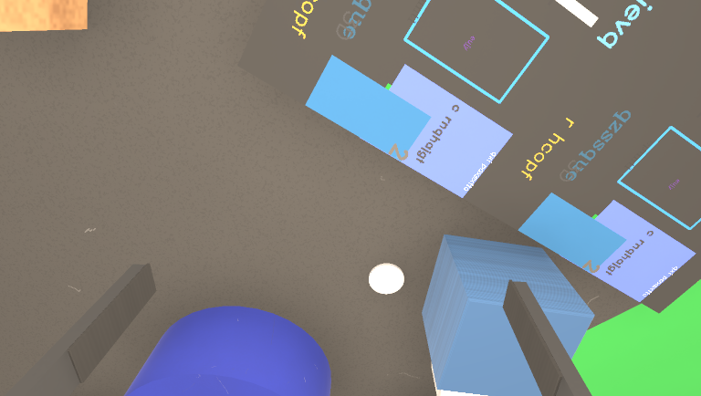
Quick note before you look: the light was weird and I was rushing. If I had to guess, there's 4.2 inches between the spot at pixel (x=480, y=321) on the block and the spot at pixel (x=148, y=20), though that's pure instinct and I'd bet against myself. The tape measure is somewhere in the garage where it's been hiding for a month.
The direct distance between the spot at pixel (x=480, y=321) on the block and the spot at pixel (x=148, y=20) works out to 7.4 inches.
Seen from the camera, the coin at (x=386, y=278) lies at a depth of 8.4 inches.
